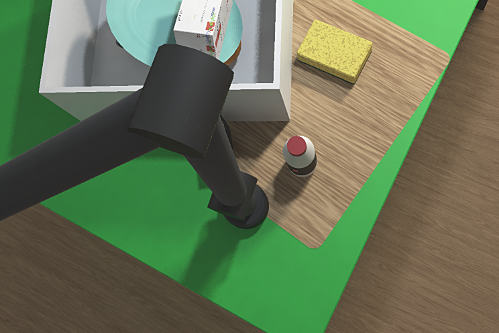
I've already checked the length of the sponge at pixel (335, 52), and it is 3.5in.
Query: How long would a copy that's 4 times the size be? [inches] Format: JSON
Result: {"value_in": 14}
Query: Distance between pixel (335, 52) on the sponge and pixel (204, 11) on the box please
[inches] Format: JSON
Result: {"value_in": 7.8}
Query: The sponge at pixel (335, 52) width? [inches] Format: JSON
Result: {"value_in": 2.4}
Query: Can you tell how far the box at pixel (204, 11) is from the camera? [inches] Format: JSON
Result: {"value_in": 28}
